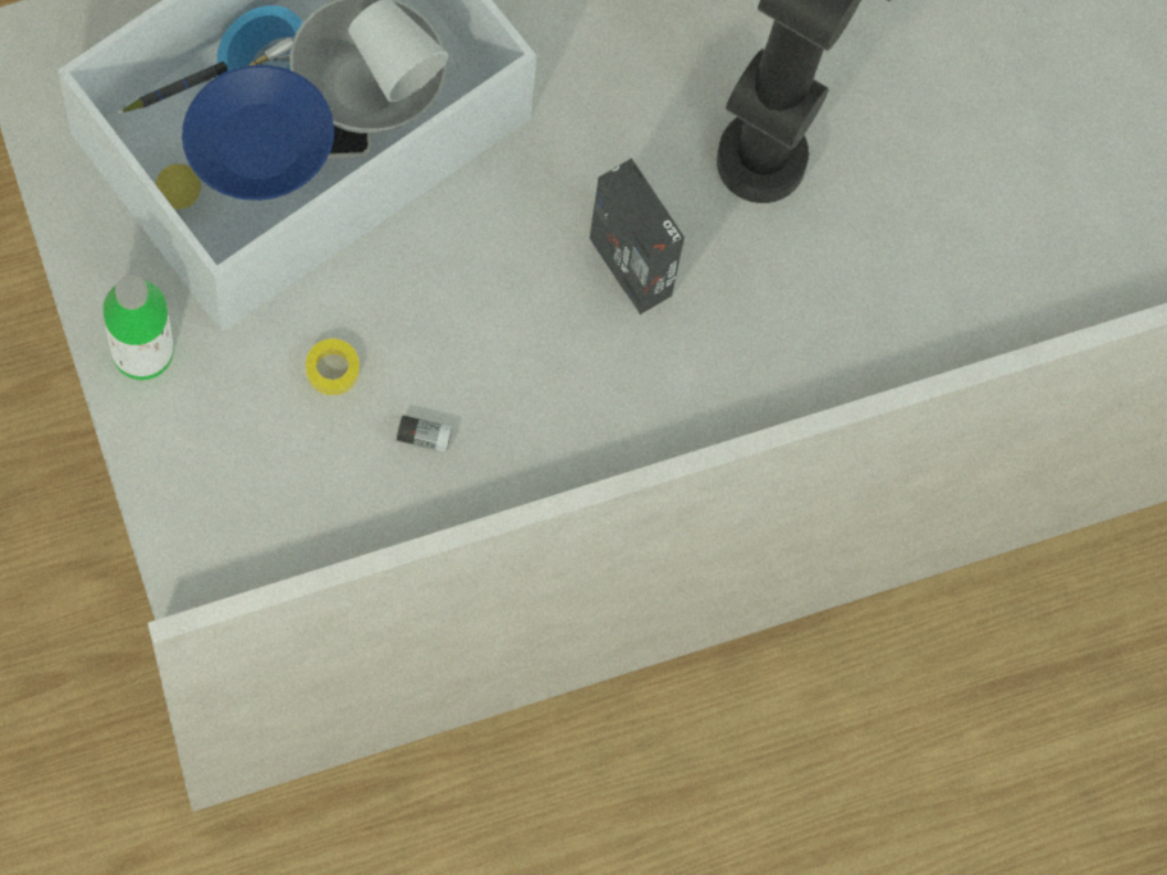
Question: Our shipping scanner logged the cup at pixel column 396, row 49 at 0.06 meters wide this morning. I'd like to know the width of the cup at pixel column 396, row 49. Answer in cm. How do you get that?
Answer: True size: about 6.0 cm (your figure)
So the width is 6.0 cm.
